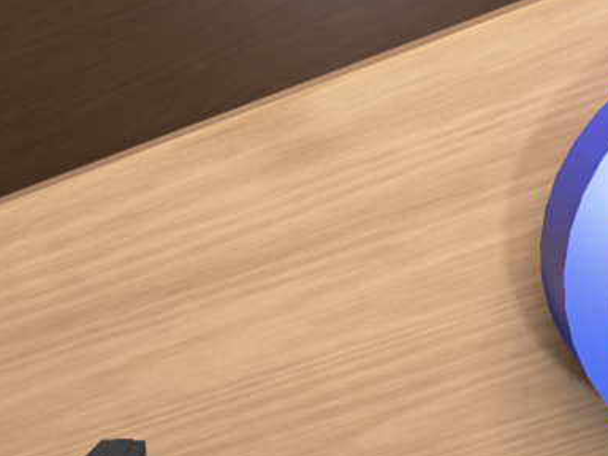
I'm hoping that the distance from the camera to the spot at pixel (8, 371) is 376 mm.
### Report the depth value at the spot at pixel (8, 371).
231 mm.

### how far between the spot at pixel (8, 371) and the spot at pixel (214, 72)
825 mm.

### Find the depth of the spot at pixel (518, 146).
213 mm.

